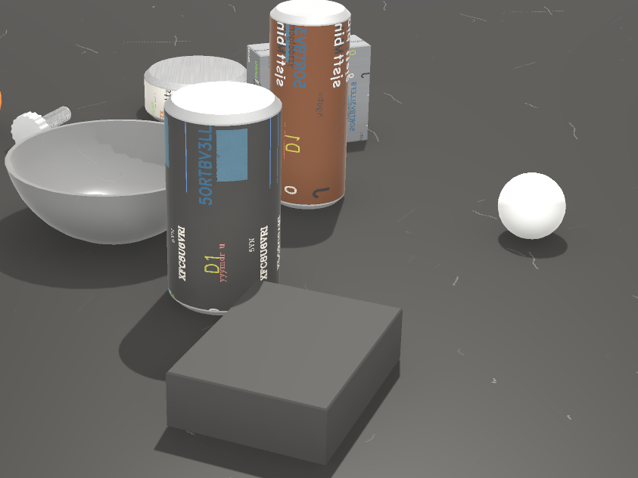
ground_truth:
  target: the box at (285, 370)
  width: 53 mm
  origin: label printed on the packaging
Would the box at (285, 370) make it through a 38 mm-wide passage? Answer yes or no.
no
